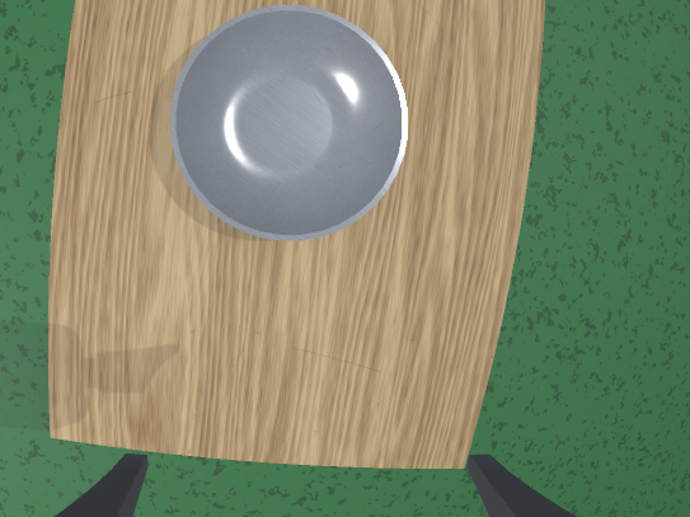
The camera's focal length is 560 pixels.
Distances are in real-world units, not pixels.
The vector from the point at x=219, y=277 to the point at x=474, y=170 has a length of 158 mm.
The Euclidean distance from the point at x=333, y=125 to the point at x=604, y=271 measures 204 mm.
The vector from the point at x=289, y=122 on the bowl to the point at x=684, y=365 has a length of 348 mm.
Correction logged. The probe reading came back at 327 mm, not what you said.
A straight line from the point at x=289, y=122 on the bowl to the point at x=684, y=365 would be 327 mm long.
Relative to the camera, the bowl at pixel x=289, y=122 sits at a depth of 272 mm.
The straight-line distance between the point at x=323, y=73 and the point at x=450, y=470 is 247 mm.
